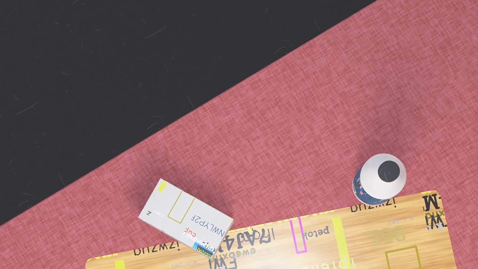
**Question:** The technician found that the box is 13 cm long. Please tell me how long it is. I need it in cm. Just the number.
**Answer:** 13

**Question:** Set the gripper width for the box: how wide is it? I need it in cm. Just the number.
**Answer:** 7

